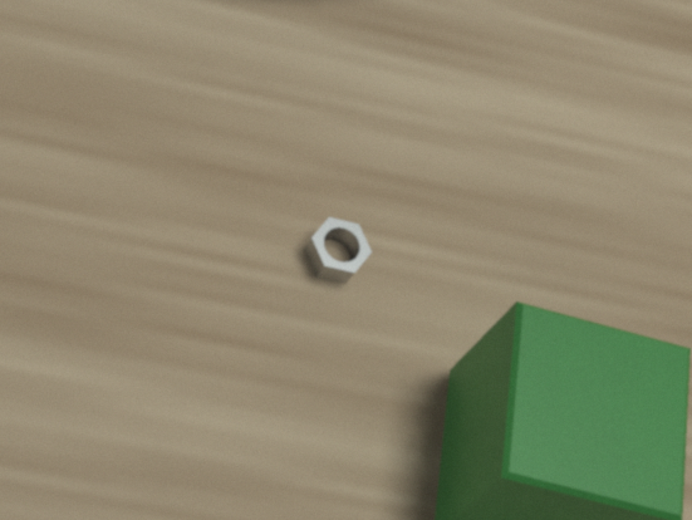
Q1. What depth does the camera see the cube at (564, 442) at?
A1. 393 millimetres

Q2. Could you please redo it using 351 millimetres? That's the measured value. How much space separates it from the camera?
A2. 351 millimetres

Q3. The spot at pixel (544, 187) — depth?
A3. 403 millimetres

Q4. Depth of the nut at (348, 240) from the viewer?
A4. 384 millimetres

